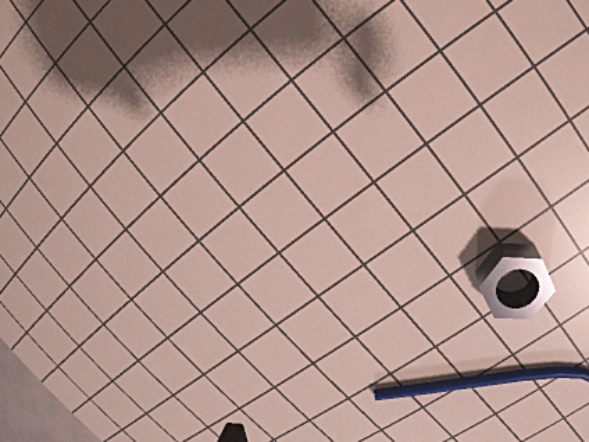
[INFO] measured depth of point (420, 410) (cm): 29.2
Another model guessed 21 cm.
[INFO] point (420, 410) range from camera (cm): 29.2
